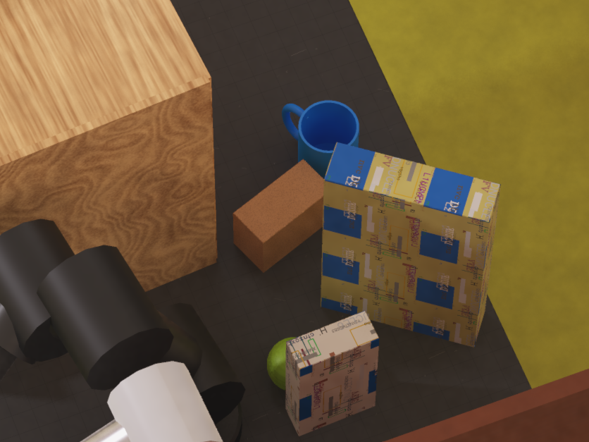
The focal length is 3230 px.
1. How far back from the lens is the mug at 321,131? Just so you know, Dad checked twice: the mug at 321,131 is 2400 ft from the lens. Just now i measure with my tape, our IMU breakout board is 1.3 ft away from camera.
That 2400 ft doesn't fit this picture. I'd estimate 12.9 ft.
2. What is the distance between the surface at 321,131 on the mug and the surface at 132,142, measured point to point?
Roughly 1.4 ft.
